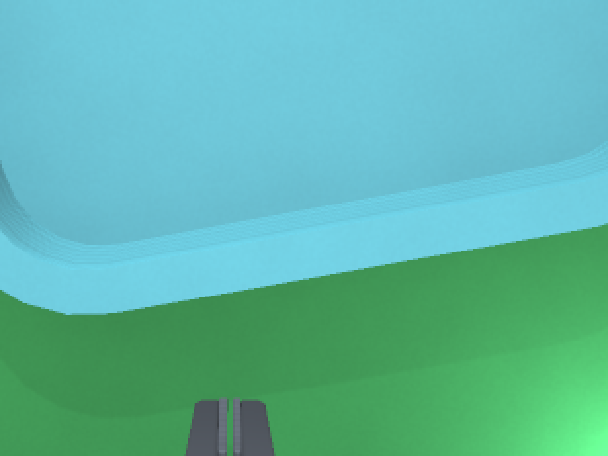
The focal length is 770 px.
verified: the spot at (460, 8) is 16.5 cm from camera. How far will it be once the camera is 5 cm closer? That comes to 11.5 cm.
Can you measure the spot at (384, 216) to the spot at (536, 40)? Measured point to point, the spot at (384, 216) and the spot at (536, 40) are 5.1 cm apart.
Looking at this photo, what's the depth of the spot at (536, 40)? Seen from the camera, the spot at (536, 40) lies at a depth of 16.8 cm.
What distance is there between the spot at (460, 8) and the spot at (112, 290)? Taking depth into account, the spot at (460, 8) and the spot at (112, 290) are 9.5 cm apart.
